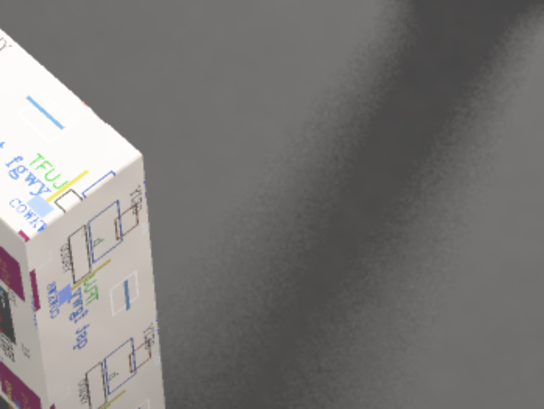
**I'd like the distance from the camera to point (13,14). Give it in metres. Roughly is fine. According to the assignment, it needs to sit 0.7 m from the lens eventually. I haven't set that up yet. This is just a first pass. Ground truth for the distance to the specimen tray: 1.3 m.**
The depth is 1.5 m.

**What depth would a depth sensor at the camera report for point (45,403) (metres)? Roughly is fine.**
Point (45,403) sits about 1.3 m away.

